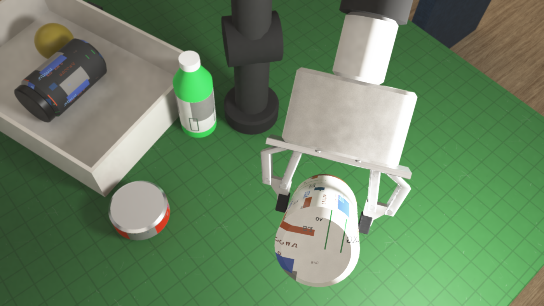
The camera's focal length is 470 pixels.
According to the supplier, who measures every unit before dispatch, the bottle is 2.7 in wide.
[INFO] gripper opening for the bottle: 2.7 in
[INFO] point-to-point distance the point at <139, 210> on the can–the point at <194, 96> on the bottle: 8.7 in
